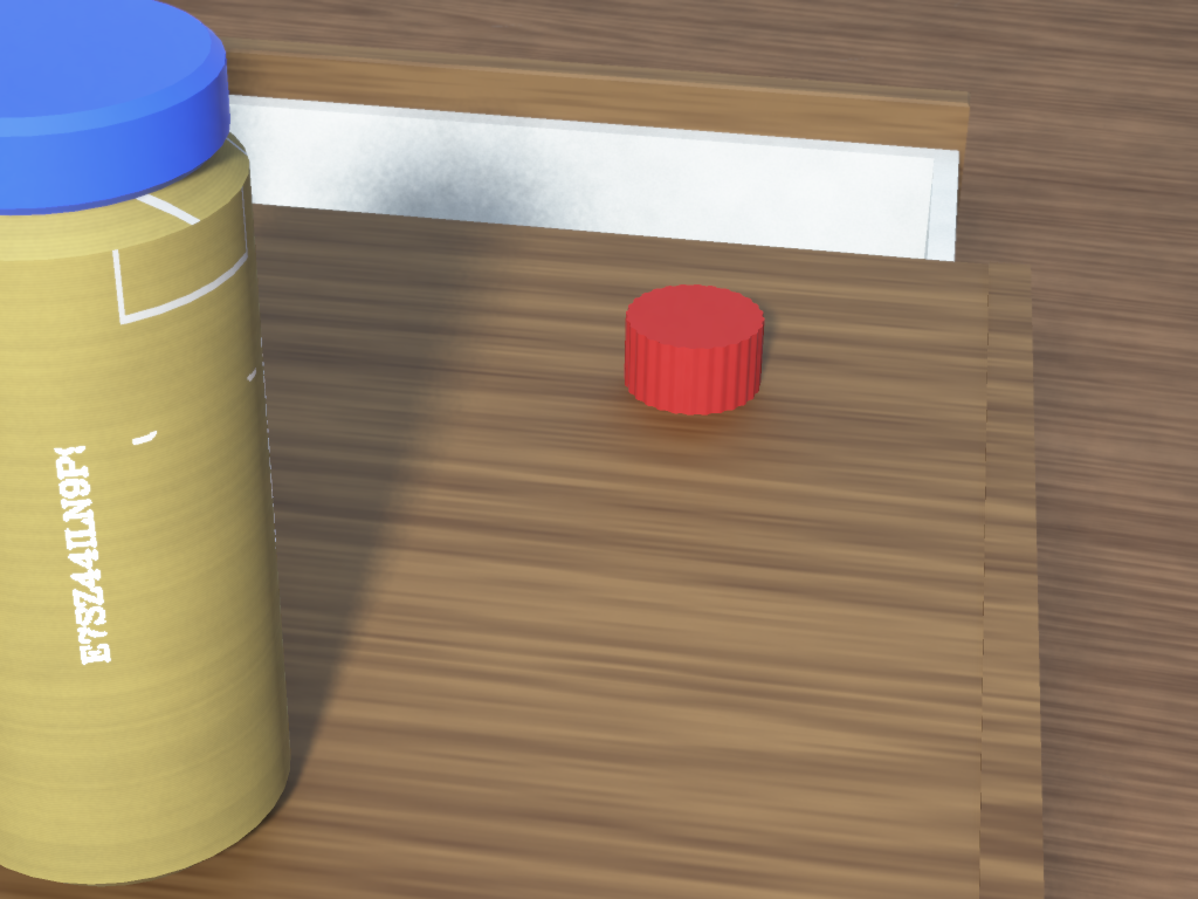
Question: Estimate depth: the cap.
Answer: Roughly 0.521 metres

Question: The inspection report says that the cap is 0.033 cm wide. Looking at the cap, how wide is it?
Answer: It looks closer to 0.033 metres, so I'd double-check that 0.033 cm.

